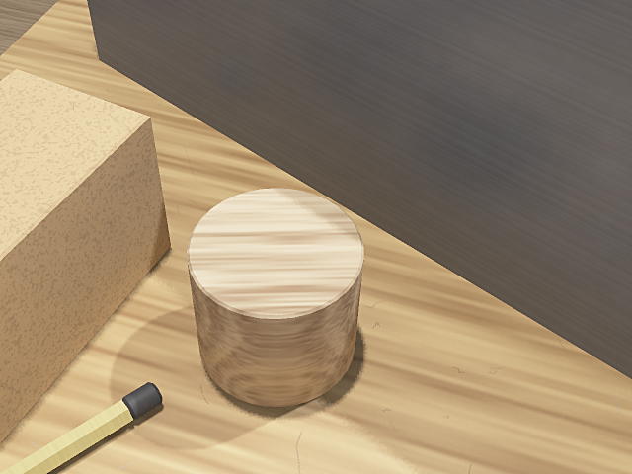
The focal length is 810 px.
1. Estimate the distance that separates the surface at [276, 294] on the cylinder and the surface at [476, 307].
Roughly 0.084 metres.
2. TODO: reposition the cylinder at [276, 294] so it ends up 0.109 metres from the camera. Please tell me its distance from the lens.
Roughly 0.212 metres.
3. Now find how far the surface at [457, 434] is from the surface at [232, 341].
Roughly 0.072 metres.
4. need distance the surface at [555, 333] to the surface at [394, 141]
Roughly 0.08 metres.
